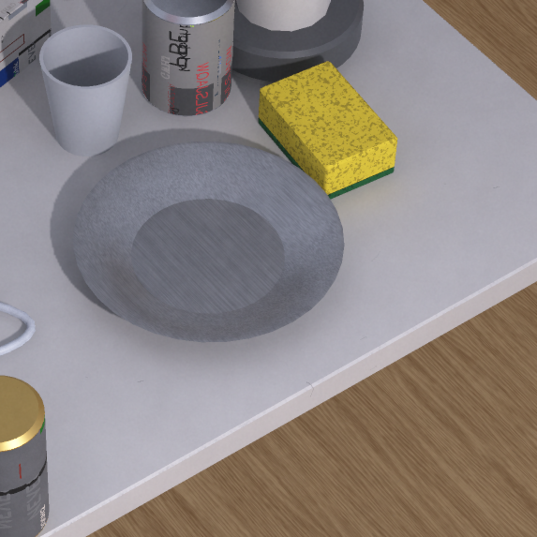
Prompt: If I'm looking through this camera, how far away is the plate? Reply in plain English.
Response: 6.4 ft, roughly.

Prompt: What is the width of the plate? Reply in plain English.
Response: Approximately 0.7 ft.

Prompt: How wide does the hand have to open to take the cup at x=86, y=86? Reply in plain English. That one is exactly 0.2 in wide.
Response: Roughly 0.2 ft. The 0.2 in figure must have the wrong number or unit.

